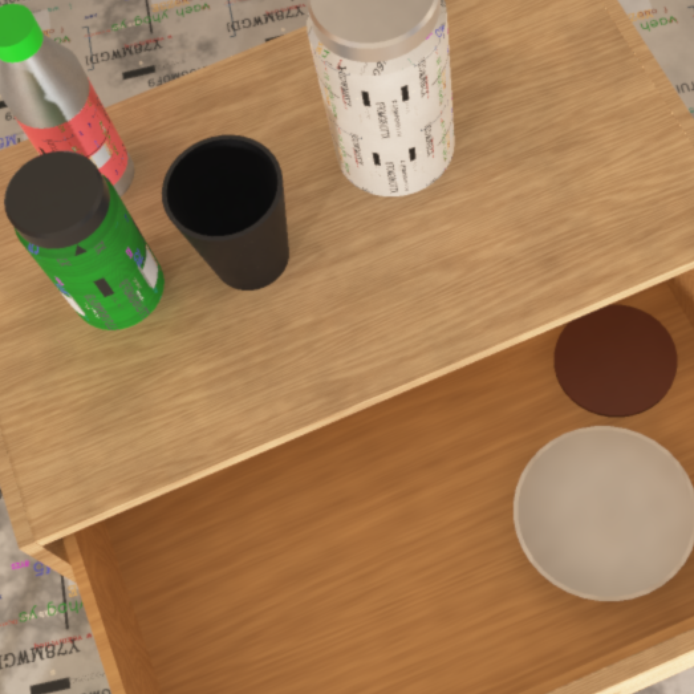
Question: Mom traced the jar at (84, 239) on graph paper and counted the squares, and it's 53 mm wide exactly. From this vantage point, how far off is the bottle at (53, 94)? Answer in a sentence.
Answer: Along the camera's viewing axis, the bottle at (53, 94) is 561 mm out.

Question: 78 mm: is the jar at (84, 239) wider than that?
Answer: No.

